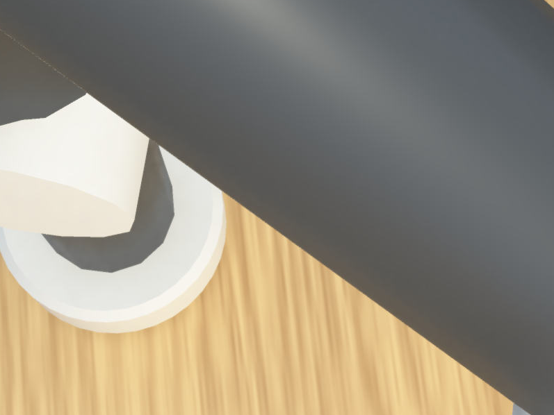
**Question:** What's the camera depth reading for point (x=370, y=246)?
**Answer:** About 18.6cm.

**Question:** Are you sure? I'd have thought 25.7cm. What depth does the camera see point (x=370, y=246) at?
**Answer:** About 18.6cm.

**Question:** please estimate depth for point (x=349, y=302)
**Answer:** About 54.6cm.

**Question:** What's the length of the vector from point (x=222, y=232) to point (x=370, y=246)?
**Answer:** About 34.7cm.

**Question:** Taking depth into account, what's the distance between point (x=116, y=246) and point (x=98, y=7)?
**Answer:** About 31.9cm.

